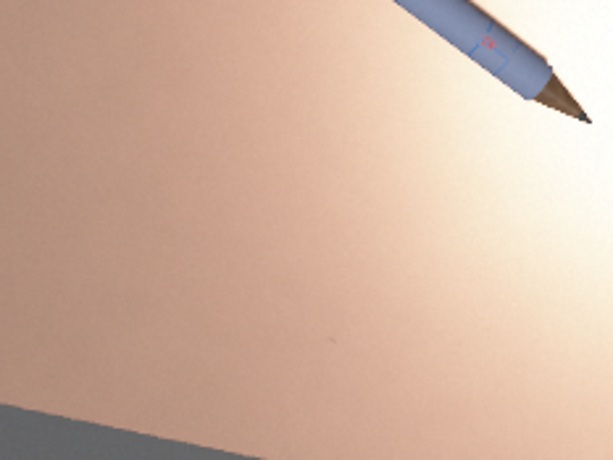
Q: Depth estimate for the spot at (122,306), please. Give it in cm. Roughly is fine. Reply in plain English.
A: The spot at (122,306) is at a depth of 39 centimeters.
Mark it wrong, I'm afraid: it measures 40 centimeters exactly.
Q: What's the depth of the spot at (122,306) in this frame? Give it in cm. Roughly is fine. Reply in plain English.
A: The distance between the lens and the spot at (122,306) is 40 centimeters.
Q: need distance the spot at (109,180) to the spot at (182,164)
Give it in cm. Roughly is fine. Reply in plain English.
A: A string stretched from the spot at (109,180) to the spot at (182,164) would measure 3 centimeters.
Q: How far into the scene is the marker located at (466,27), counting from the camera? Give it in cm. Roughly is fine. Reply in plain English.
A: The camera sees the marker located at (466,27) at a depth of 32 centimeters.
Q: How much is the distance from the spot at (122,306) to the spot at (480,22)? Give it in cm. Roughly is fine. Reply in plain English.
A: The vector from the spot at (122,306) to the spot at (480,22) has a length of 17 centimeters.
